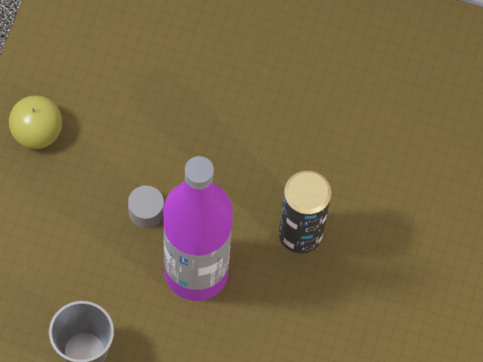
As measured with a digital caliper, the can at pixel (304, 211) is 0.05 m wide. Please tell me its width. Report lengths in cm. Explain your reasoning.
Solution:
Physical span = 5.0 cm, as given
Answer: 5.0 cm
